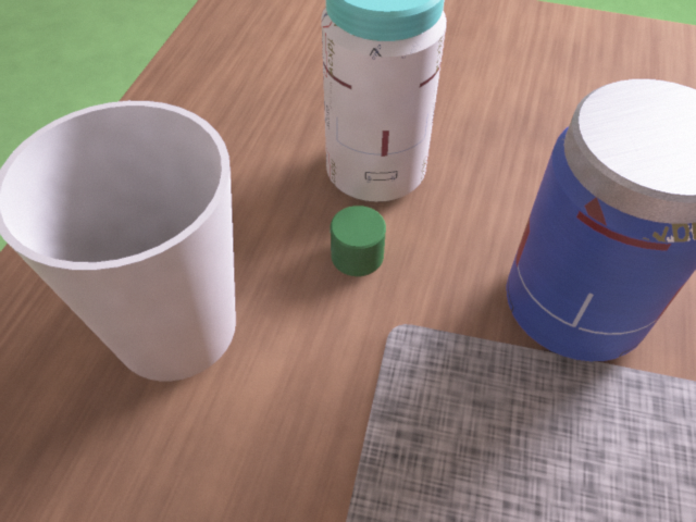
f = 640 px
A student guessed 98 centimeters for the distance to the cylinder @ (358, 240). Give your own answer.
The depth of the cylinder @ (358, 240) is 32.4 centimeters.
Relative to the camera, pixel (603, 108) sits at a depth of 24.4 centimeters.
